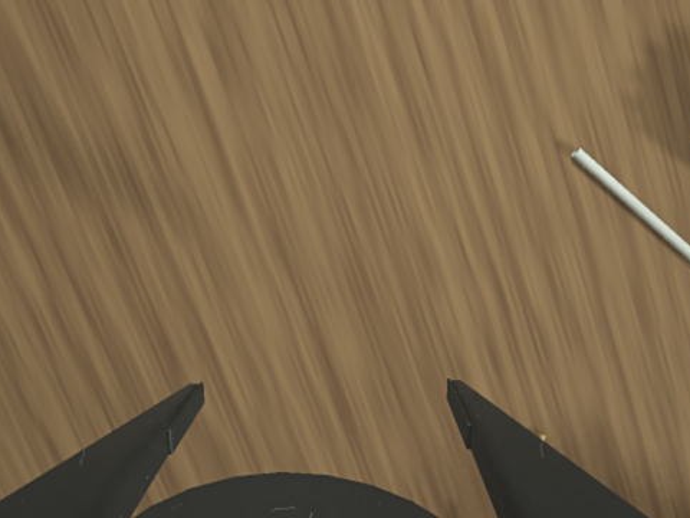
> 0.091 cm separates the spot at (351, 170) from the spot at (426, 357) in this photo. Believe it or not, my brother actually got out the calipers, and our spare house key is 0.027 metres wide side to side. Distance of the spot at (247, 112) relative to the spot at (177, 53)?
0.037 metres
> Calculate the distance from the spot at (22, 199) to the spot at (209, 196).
0.079 metres
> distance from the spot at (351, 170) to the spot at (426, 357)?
Roughly 0.091 metres. The 0.091 cm figure must have the wrong number or unit.
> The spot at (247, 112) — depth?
0.218 metres
